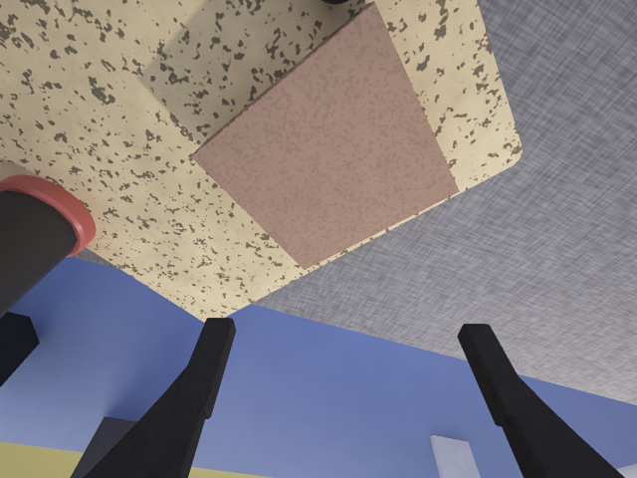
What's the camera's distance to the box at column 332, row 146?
~207 mm
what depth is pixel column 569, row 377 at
~483 mm
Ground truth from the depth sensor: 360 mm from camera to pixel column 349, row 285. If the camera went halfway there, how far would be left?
180 mm
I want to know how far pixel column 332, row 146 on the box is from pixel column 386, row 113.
~43 mm
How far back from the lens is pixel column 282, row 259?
~334 mm
